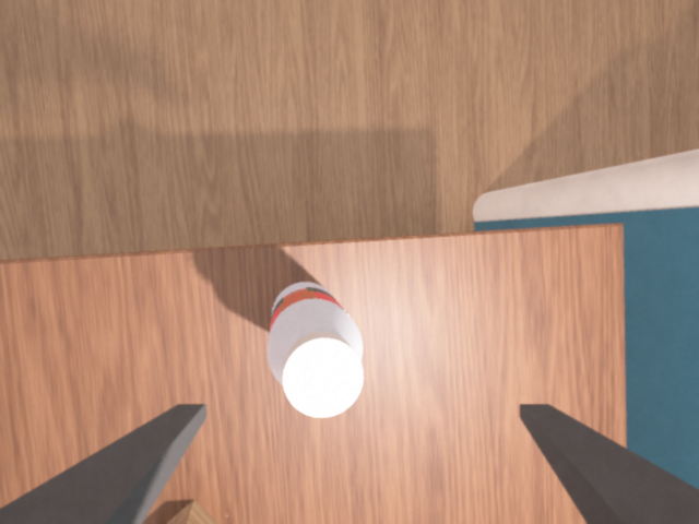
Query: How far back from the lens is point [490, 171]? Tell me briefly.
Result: Depth: 1029 mm.
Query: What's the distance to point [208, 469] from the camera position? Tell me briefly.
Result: 299 mm.
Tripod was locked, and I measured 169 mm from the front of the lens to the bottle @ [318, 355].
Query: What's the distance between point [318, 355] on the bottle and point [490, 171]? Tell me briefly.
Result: Straight line: 963 mm.
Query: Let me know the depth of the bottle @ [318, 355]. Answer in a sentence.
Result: That's given as 169 mm.
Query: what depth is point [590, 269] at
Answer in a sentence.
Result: The camera is 334 mm from point [590, 269].
